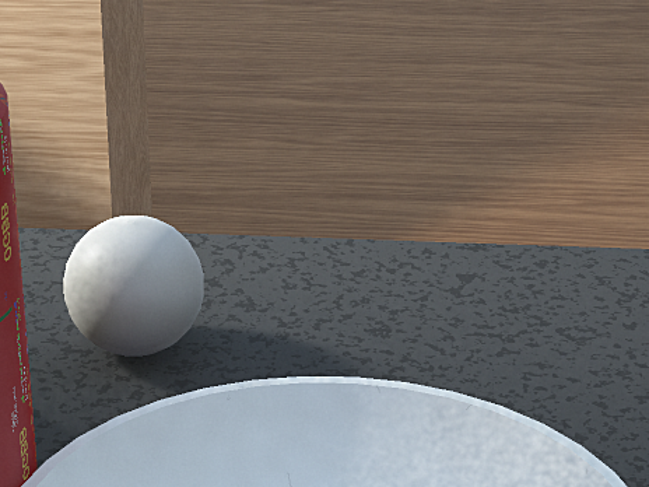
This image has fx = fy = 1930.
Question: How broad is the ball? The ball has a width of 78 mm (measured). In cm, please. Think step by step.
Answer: Actual size ≈ 7.8 cm, as given
There's nothing to calculate: the width is 7.8 cm.
